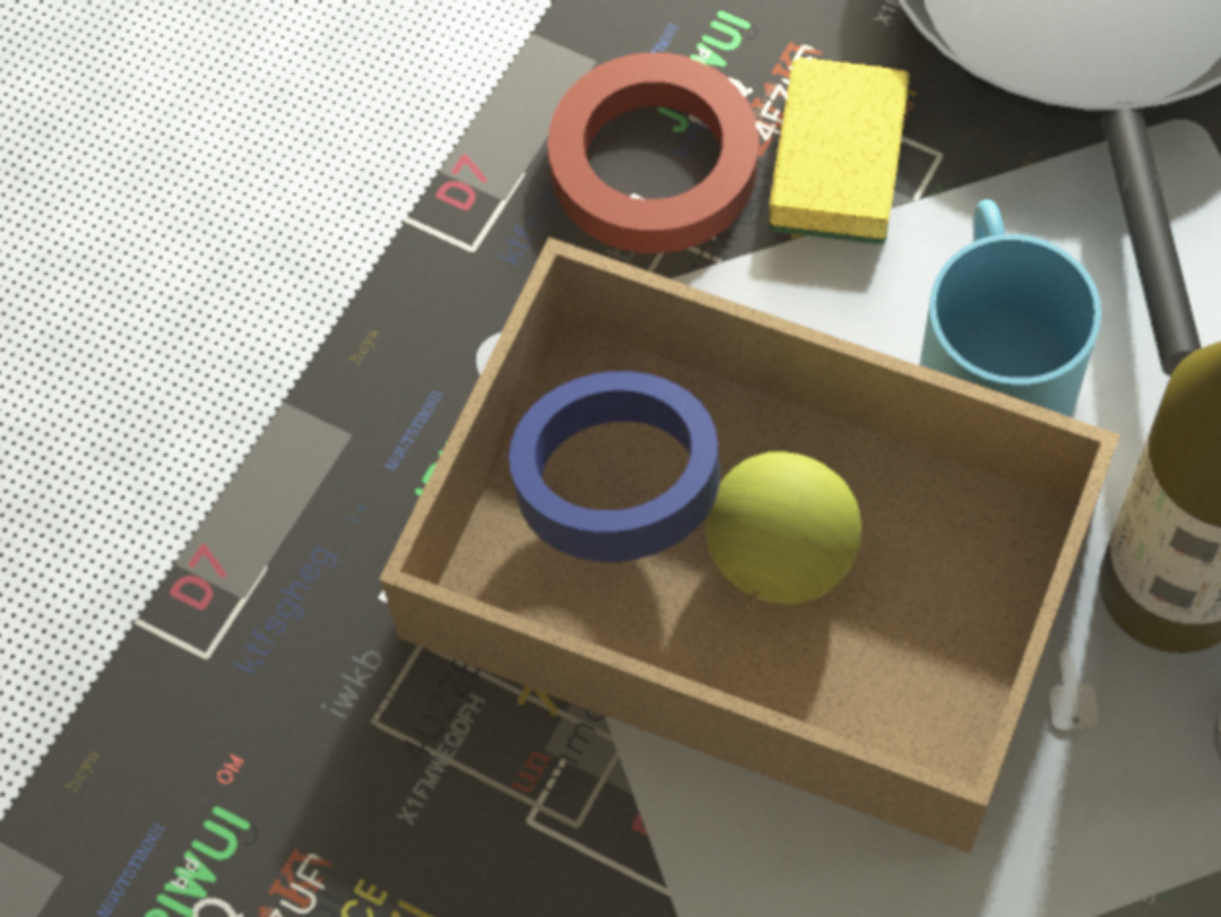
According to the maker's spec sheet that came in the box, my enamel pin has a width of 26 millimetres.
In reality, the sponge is 63 millimetres wide.
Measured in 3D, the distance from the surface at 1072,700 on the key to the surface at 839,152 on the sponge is 323 millimetres.
